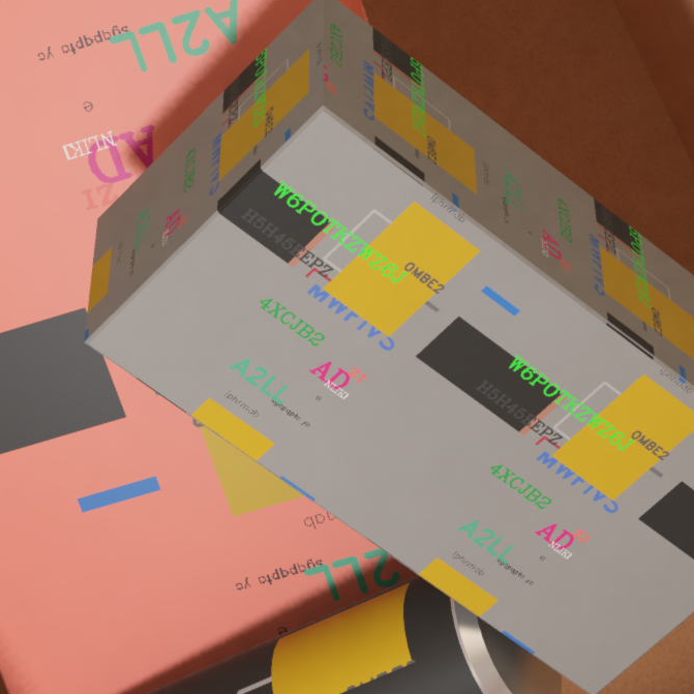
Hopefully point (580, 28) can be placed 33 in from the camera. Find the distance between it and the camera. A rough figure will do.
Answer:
44 in
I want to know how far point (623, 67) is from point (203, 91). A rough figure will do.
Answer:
9 in
